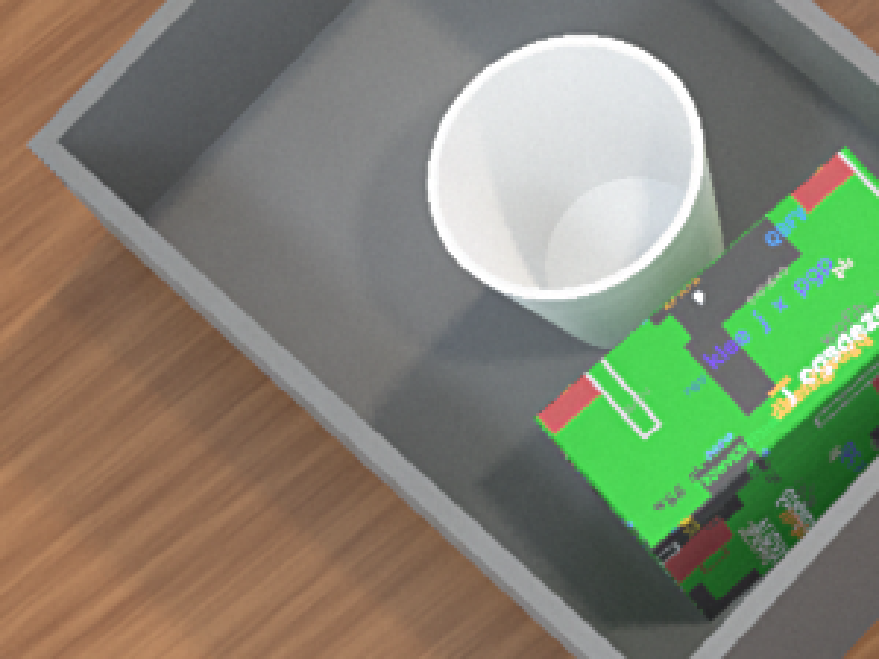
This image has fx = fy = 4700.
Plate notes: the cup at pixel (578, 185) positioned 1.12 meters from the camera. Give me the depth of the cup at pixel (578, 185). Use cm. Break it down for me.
Depth = 112.0 cm (your figure)
So the depth is 112.0 cm.
